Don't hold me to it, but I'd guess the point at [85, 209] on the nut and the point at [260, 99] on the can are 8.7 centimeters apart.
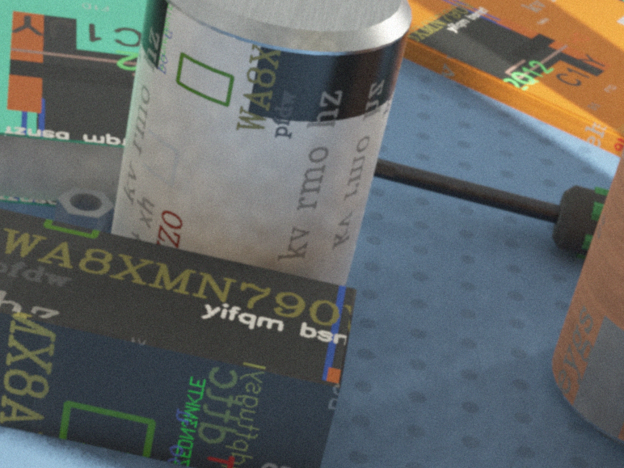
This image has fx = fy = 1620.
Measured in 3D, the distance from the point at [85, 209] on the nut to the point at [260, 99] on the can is 12 centimeters.
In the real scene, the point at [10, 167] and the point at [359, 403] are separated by 14.1 centimeters, point to point.
